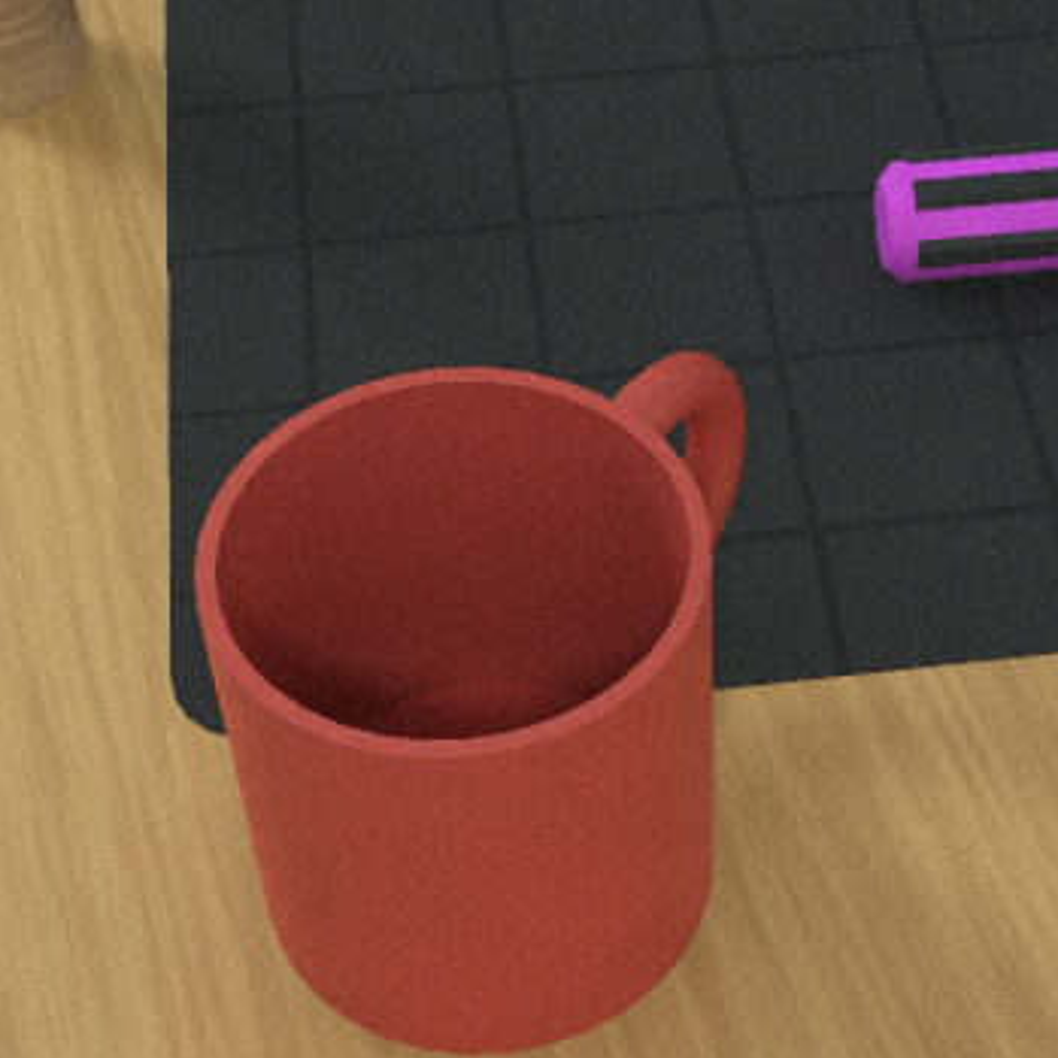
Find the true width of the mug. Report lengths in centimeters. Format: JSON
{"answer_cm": 7.1}
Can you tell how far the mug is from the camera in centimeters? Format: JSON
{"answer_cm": 46.5}
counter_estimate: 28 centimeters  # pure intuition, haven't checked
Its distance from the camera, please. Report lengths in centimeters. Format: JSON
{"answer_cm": 46.5}
